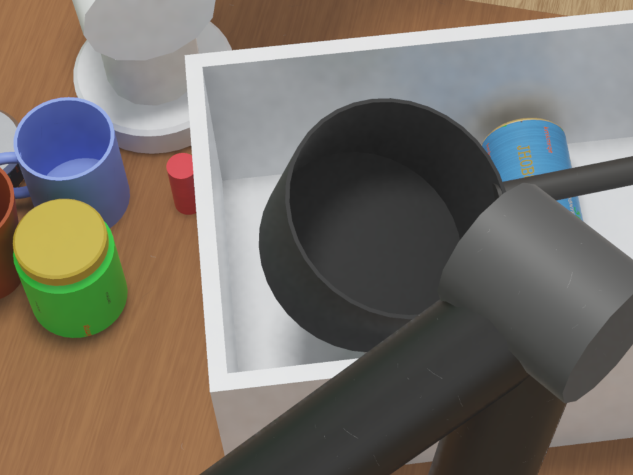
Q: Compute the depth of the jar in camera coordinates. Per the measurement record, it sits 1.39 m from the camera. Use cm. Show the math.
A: Distance ~ 139.0 cm (as stated)
So the depth is 139.0 cm.
